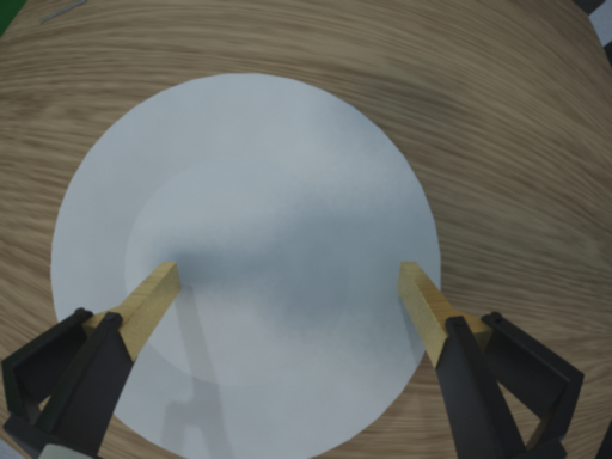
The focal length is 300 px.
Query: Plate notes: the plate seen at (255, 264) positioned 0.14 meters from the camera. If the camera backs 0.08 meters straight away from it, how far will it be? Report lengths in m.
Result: It works out to 0.22 meters.
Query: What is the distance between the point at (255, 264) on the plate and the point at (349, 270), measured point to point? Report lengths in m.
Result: I get 0.046 meters.
